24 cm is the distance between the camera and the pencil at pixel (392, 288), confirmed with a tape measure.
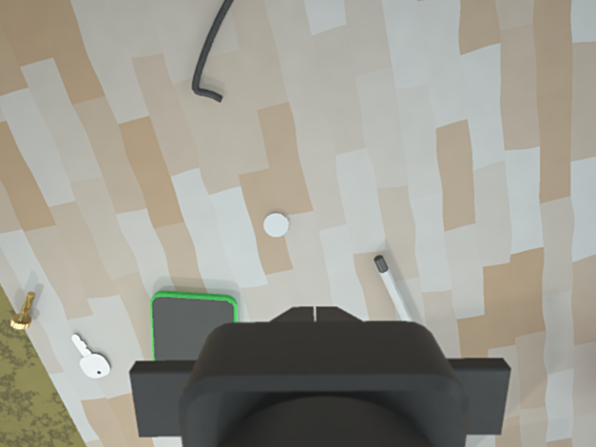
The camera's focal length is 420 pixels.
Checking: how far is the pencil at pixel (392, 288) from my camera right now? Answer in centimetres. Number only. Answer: 24
